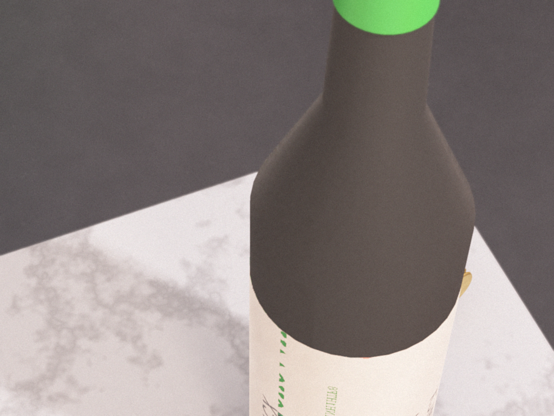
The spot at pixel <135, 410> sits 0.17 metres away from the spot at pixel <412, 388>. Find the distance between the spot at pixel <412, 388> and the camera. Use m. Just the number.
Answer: 0.5
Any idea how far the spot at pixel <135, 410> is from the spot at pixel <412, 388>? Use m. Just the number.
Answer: 0.17
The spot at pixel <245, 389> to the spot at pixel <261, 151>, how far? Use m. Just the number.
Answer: 1.19
